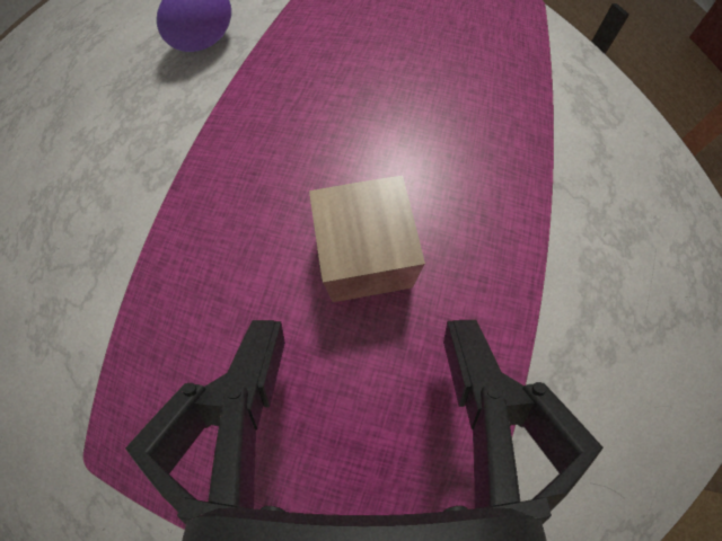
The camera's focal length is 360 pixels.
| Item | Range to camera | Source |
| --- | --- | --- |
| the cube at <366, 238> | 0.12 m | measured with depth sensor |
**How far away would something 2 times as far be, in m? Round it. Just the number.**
0.24

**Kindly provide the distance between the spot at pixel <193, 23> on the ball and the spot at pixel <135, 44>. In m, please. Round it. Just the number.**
0.1

